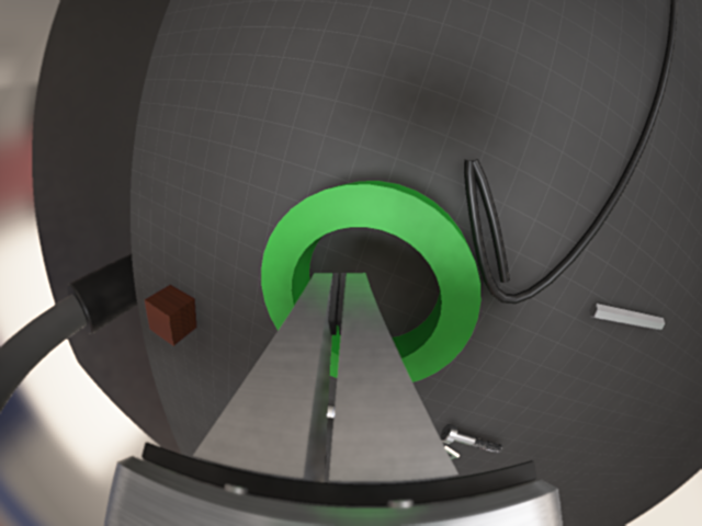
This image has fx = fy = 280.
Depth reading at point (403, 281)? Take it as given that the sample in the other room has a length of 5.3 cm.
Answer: Roughly 15.1 cm.
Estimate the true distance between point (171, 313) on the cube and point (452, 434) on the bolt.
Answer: 22.7 cm or so.
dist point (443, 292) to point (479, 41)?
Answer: roughly 12.6 cm
